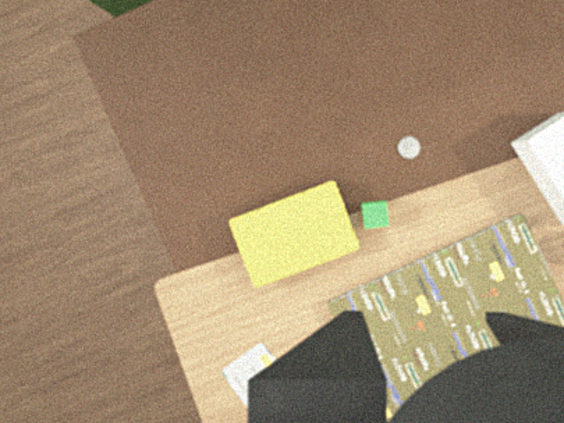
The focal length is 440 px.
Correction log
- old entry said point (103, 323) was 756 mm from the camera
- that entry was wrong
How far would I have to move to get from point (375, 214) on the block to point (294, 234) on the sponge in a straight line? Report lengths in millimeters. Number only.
81
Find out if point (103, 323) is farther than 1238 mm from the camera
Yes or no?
Yes
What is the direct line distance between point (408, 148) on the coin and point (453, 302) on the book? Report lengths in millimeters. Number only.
163
